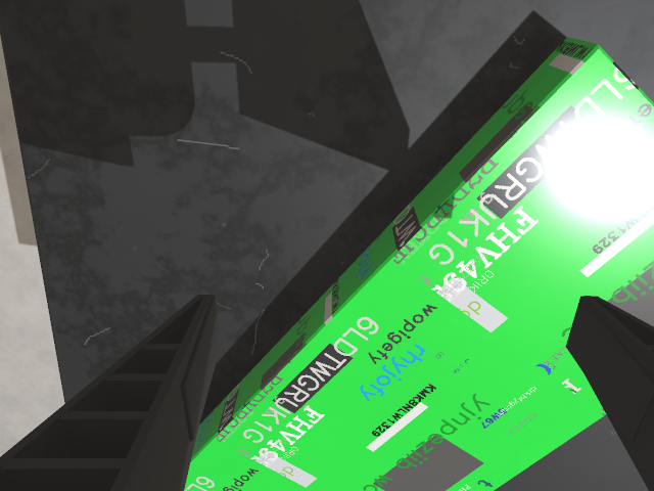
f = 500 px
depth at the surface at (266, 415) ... 20.3cm
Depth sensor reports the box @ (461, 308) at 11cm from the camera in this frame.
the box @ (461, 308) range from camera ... 11cm
